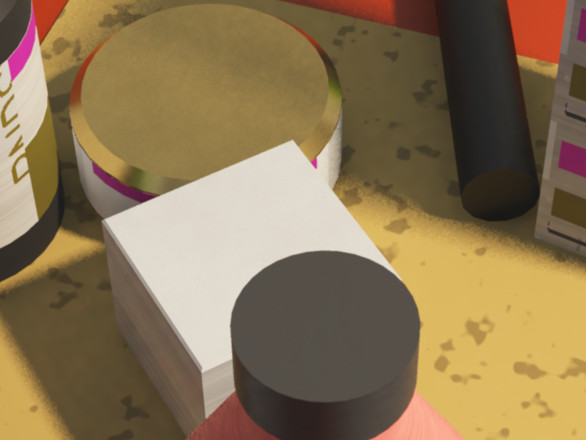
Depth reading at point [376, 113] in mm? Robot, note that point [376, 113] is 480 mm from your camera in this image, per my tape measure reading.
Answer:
480
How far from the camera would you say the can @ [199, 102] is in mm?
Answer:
444
